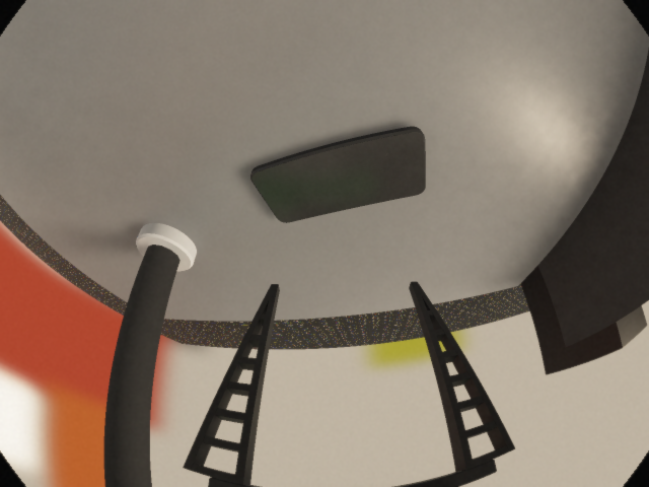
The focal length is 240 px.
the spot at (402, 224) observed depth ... 265 mm
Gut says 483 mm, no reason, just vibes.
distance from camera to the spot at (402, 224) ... 265 mm
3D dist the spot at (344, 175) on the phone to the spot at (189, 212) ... 176 mm
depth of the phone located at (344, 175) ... 198 mm
